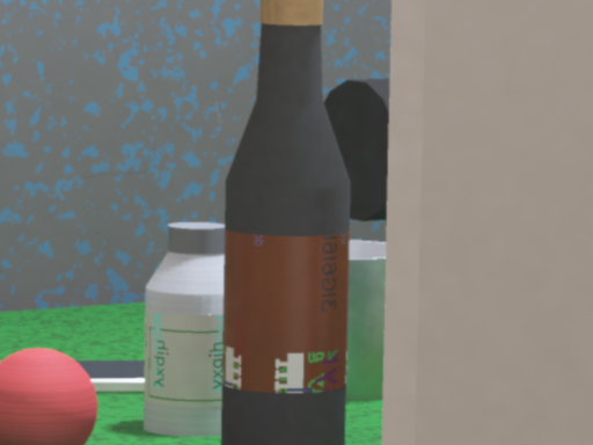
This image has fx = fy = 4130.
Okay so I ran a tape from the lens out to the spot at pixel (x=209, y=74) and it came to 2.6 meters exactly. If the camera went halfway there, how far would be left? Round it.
1.3 meters

